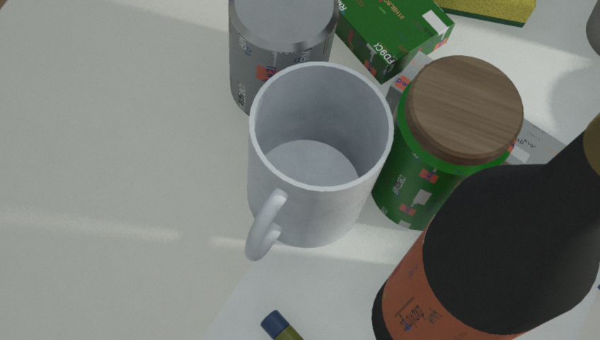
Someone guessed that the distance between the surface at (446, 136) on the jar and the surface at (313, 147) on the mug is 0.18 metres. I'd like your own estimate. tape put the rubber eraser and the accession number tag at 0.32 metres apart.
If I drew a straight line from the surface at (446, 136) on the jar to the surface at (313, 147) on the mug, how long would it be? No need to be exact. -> 0.15 metres
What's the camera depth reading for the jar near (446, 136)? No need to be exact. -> 0.41 metres
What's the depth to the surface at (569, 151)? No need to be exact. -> 0.25 metres
